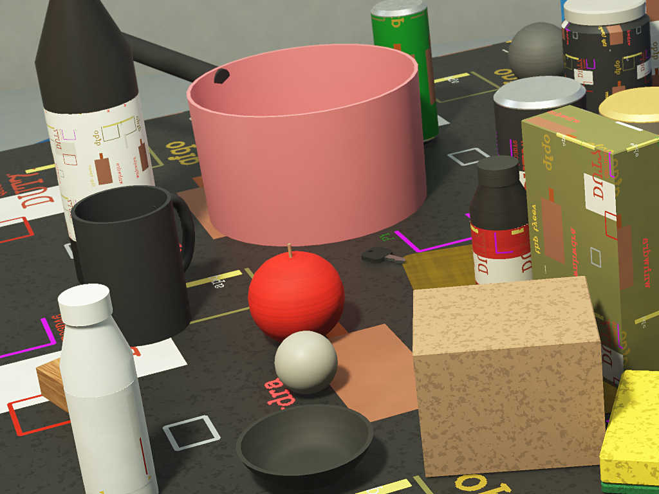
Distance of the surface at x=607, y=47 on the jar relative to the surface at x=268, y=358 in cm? 51 cm.
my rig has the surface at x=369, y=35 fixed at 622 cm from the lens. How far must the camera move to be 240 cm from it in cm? 382 cm.
